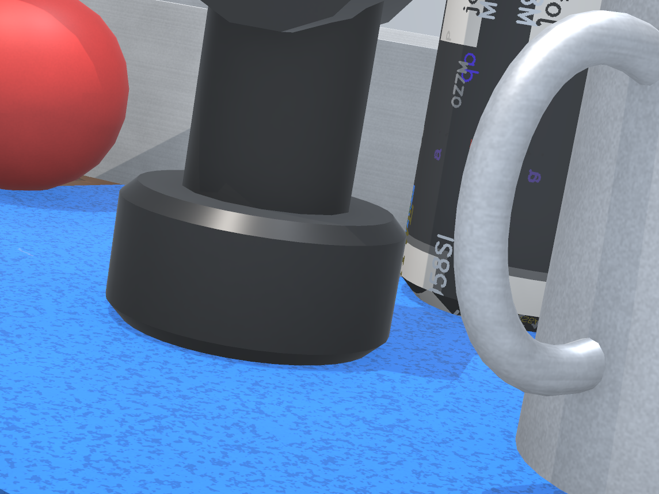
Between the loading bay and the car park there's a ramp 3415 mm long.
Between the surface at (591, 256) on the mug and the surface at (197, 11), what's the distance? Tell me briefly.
Around 299 mm, point to point.
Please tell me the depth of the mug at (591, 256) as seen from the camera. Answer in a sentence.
I'd say 266 mm.
